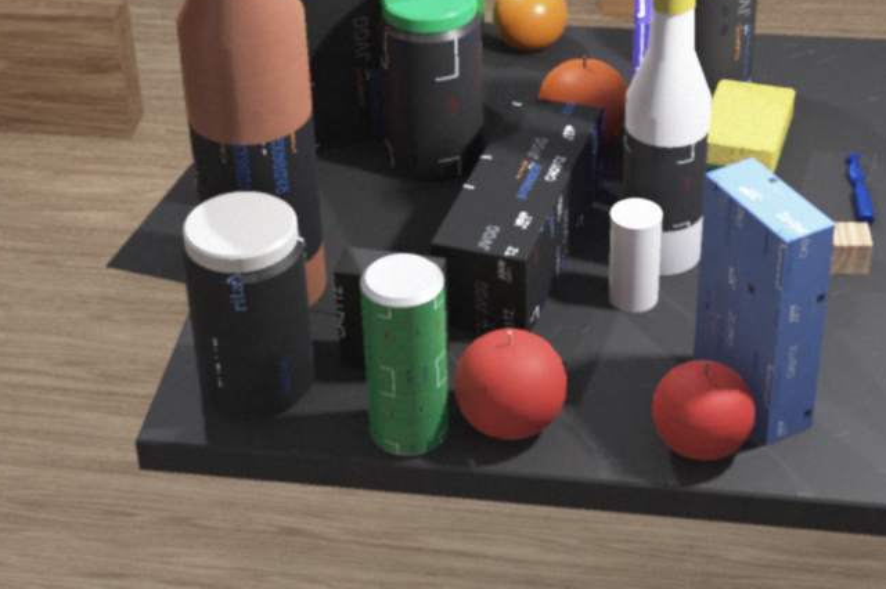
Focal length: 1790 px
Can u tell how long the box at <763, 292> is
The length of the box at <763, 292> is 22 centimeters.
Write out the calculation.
Physical size = 22.0 cm (as stated)
Answer: 22.0 cm
